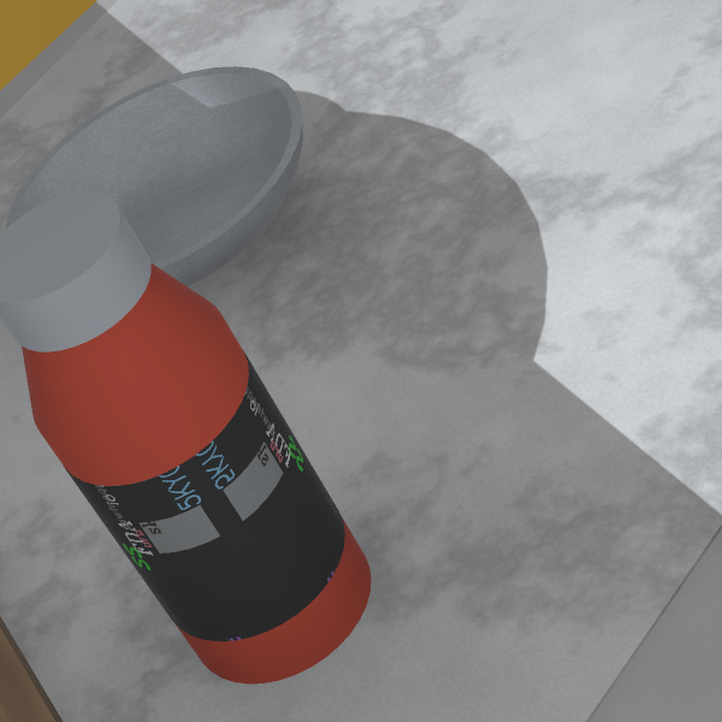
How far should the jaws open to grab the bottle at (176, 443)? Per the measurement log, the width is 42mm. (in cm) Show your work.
True span ≈ 4.2 cm (your figure)
Answer: 4.2 cm
